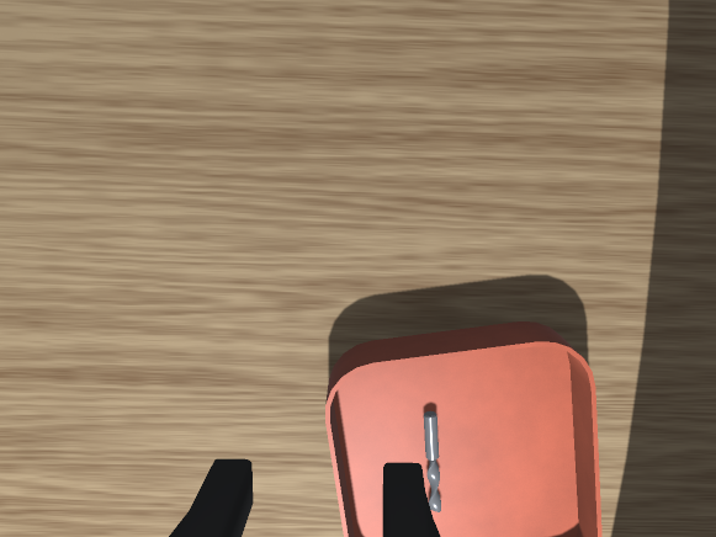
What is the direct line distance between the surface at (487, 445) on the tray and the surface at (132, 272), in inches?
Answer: 10.5 inches.
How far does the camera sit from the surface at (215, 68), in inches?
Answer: 14 inches.
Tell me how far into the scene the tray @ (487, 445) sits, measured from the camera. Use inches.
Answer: 16.1 inches.
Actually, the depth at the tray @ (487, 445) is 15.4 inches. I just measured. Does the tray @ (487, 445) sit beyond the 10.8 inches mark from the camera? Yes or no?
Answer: Yes.
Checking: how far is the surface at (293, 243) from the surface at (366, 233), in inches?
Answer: 1.8 inches.
